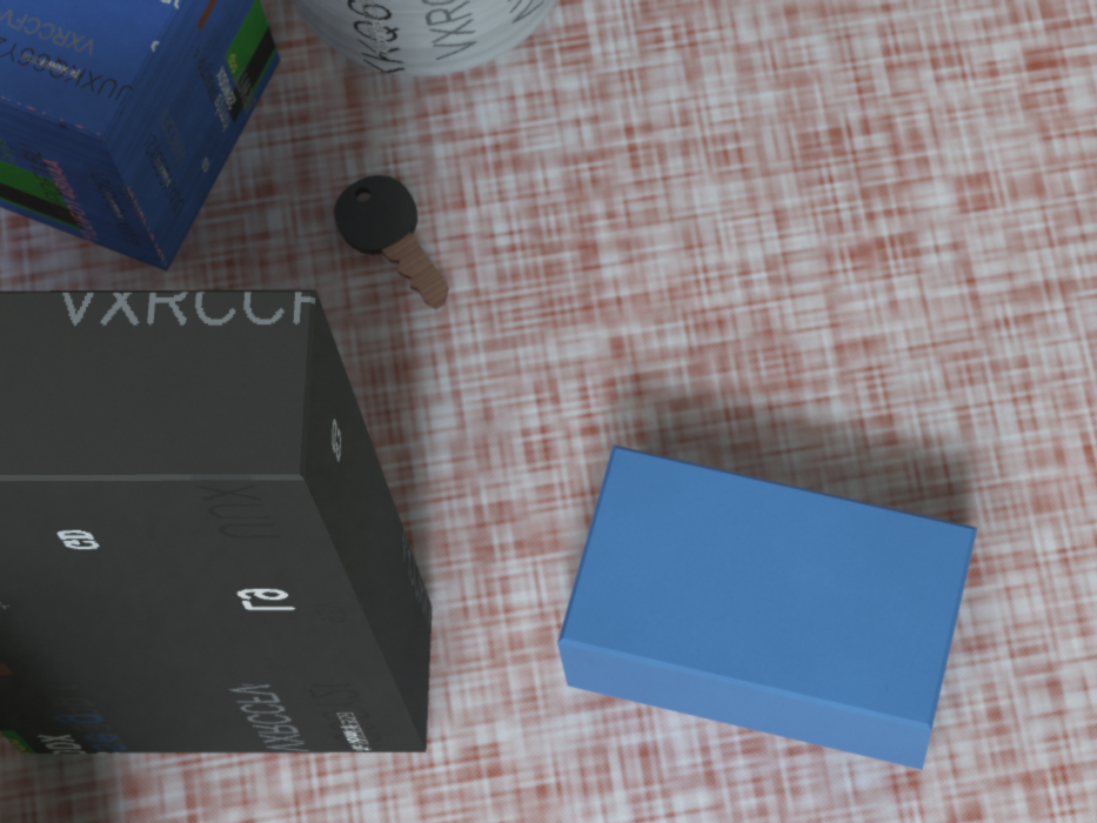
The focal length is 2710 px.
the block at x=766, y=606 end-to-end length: 3.4in
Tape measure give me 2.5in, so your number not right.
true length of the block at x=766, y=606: 2.5in
